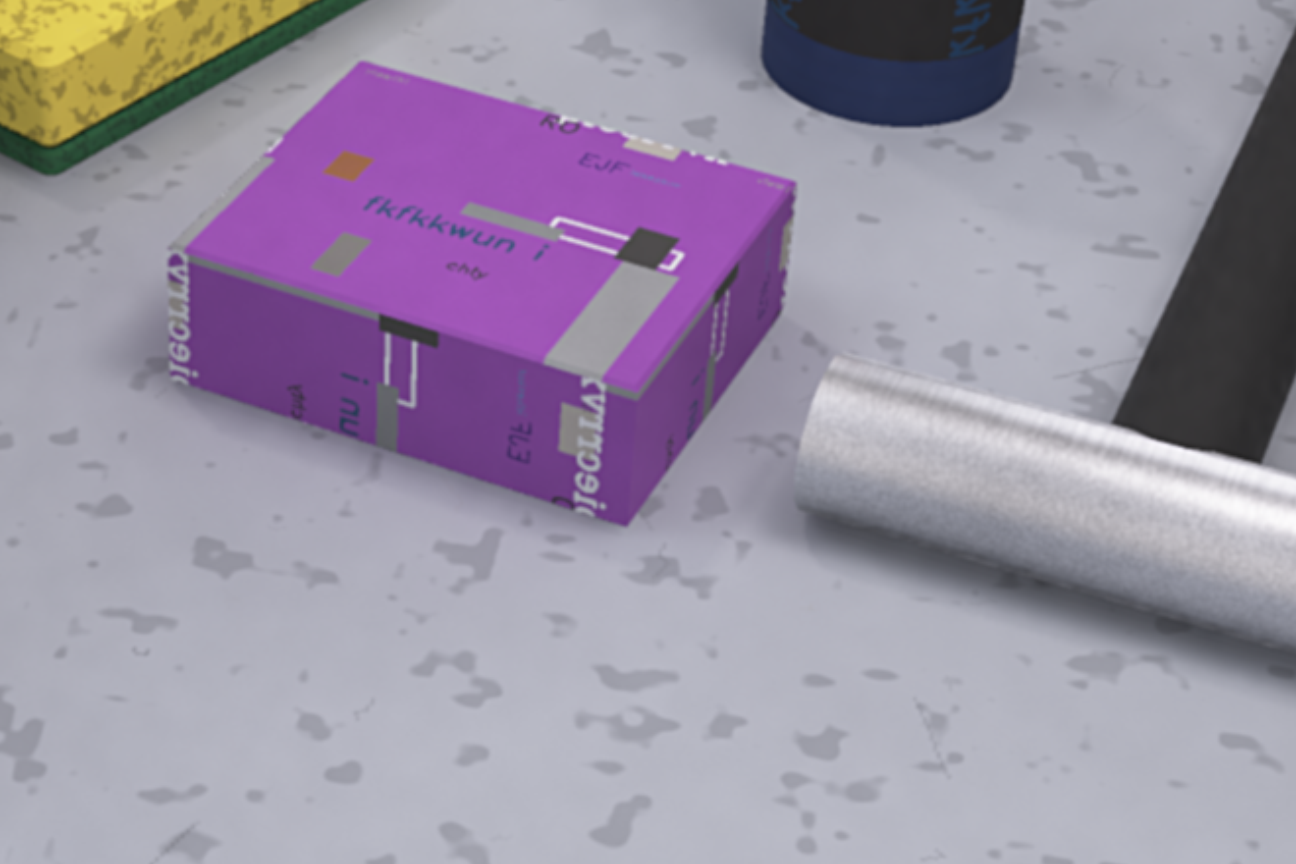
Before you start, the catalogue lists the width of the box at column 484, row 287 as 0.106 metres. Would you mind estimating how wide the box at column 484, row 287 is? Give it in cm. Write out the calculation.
Real span = 10.6 cm (your figure)
There's nothing to calculate: the width is 10.6 cm.
